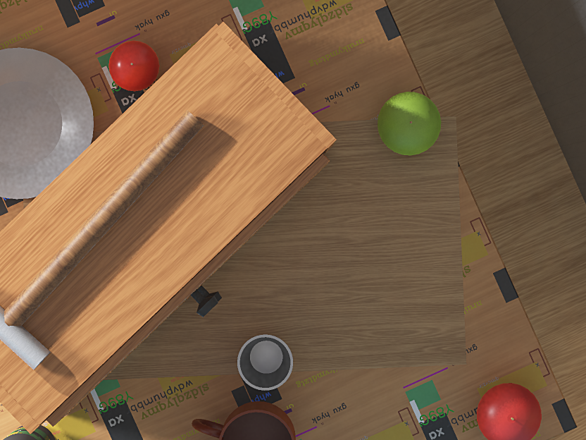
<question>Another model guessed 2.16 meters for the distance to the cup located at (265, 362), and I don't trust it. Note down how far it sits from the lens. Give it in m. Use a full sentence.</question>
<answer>The camera is separated from the cup located at (265, 362) by 2.64 meters.</answer>
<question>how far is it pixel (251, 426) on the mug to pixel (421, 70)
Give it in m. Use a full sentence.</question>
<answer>The 3D distance between pixel (251, 426) on the mug and pixel (421, 70) comes to 1.05 meters.</answer>
